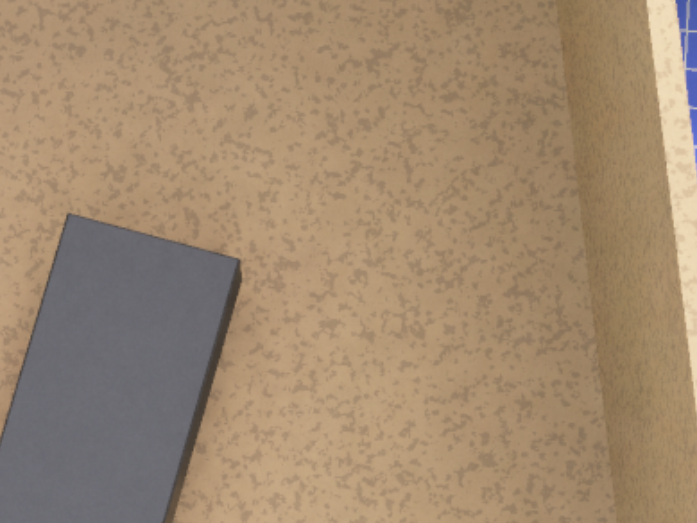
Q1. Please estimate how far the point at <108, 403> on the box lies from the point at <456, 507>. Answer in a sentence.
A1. They're about 11 centimeters apart.

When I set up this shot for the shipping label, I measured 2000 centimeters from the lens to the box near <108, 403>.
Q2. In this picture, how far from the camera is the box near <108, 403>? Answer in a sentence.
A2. It looks closer to 114.4 centimeters, so I'd double-check that 2000 centimeters.

